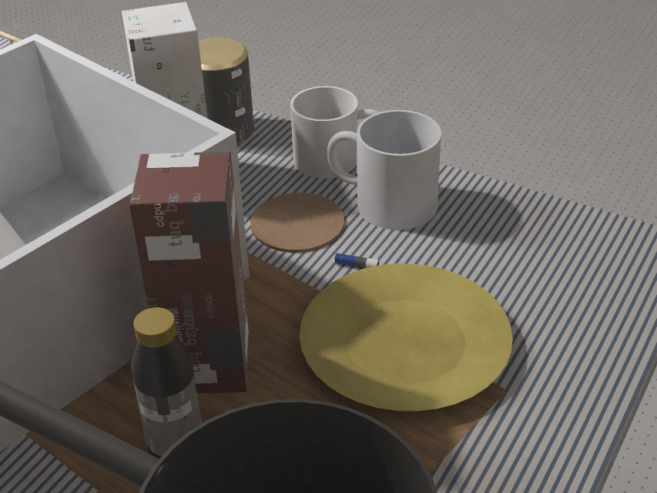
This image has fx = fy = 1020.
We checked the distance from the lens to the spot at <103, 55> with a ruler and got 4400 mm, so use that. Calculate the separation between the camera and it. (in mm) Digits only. 4400
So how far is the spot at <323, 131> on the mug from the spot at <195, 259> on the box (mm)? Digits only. 472
